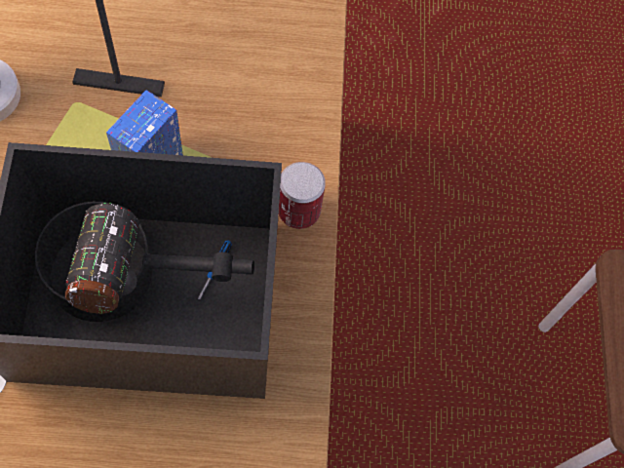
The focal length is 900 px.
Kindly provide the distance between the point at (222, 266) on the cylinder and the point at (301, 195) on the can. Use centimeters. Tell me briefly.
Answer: Estimated: 18 cm.
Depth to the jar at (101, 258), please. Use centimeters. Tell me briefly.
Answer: Roughly 126 cm from the viewpoint.
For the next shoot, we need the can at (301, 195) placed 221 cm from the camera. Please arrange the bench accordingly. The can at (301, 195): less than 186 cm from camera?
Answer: Yep.
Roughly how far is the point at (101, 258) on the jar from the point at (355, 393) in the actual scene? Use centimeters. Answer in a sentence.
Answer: They're about 113 cm apart.
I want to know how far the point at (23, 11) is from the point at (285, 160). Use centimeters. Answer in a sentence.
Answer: I get 57 cm.
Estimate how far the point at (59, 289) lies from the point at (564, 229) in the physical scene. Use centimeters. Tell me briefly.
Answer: Roughly 150 cm.
